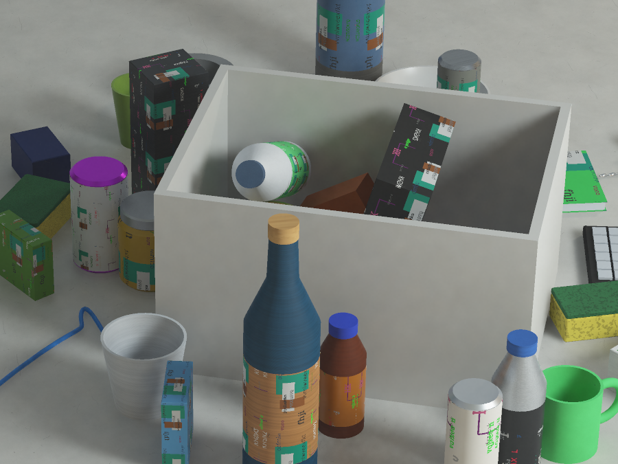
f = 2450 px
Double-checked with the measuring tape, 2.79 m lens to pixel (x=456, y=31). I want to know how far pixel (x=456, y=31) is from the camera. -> 2.79 m
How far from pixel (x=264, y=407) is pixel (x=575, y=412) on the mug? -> 0.27 m
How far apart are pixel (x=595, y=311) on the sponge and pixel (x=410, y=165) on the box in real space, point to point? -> 0.22 m
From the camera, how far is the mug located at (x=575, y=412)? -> 2.06 m
